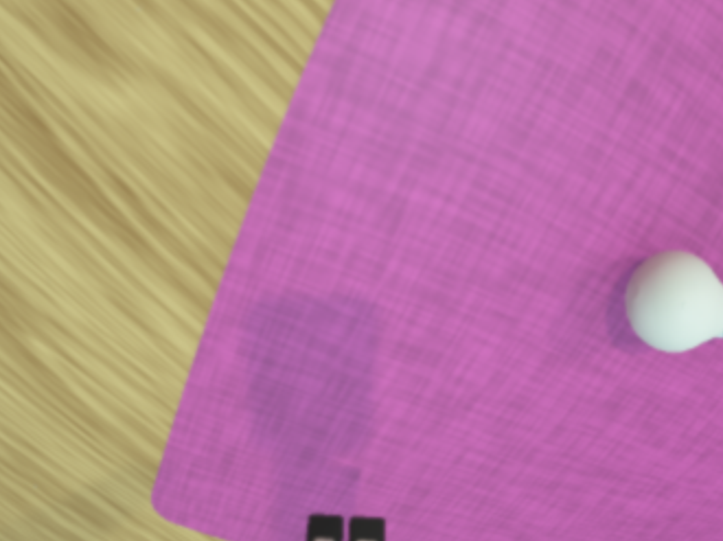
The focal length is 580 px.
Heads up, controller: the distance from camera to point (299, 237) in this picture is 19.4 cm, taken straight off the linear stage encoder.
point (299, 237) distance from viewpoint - 19.4 cm
